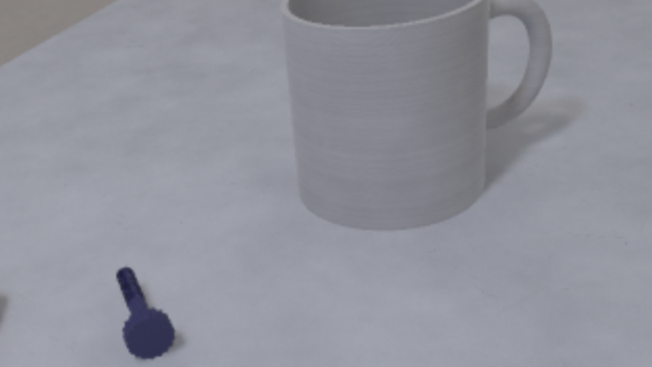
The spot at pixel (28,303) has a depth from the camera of 35.2 cm.
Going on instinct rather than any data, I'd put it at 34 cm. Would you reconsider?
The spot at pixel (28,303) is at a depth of 35.2 cm.
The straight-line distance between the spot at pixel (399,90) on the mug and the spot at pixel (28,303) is 18 cm.
